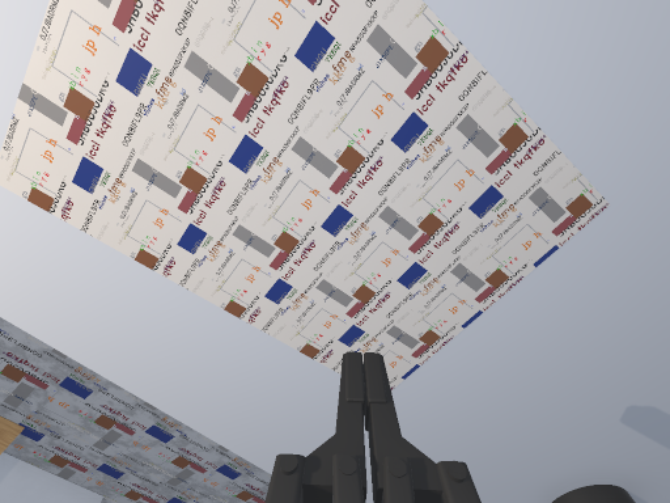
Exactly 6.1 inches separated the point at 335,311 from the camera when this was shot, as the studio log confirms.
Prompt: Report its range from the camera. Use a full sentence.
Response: The scene depth at the point at 335,311 is 6.1 inches.

